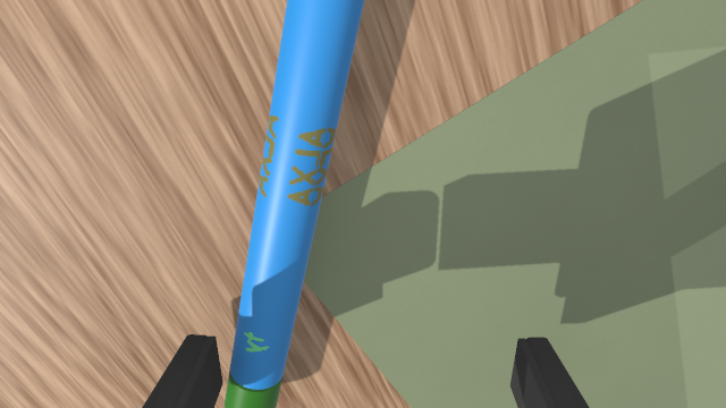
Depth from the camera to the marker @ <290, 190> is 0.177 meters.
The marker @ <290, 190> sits 0.177 meters from the camera.
